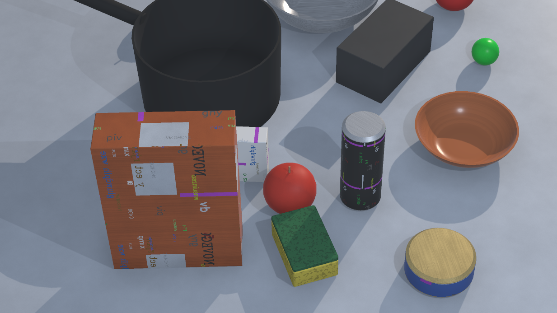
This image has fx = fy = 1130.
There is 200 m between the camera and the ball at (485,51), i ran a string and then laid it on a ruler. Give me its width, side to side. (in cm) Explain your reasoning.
200 m can't be right, so I'll go by the picture.
Depth ≈ 161.2 cm
Edge pixels: (471, 51), (498, 51)
Apparent size = 498 − 471 = 27 px
True size = depth × apparent size / focal length = 161.2 × 27 / 1130 = 3.9 cm
